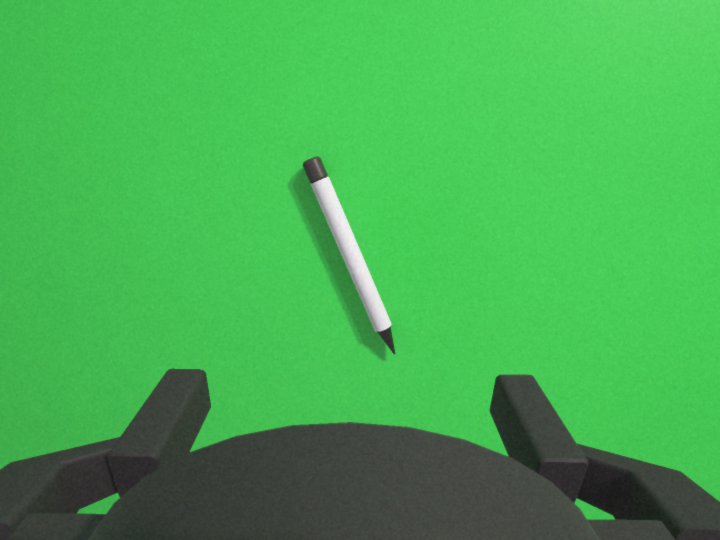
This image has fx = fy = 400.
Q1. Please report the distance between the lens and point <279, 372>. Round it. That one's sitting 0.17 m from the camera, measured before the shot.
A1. 0.17 m

